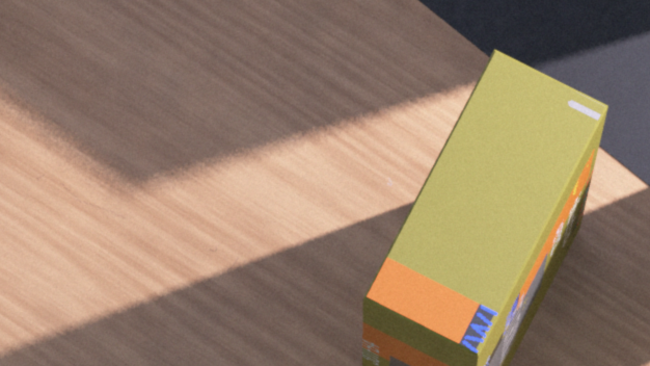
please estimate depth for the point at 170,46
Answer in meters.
1.6 meters
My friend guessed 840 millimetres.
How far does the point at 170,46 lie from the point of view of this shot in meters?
1.6 meters
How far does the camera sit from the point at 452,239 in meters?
1.4 meters
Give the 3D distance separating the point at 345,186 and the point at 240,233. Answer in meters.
0.04 meters
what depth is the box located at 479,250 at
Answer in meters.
1.4 meters
